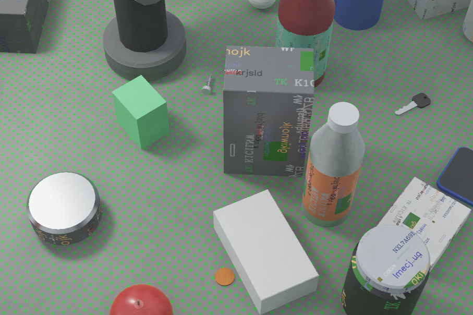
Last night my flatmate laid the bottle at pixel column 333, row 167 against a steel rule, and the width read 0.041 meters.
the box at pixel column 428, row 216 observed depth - 0.664 meters
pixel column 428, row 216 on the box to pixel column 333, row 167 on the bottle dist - 0.115 meters
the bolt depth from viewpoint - 0.766 meters
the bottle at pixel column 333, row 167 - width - 0.041 meters
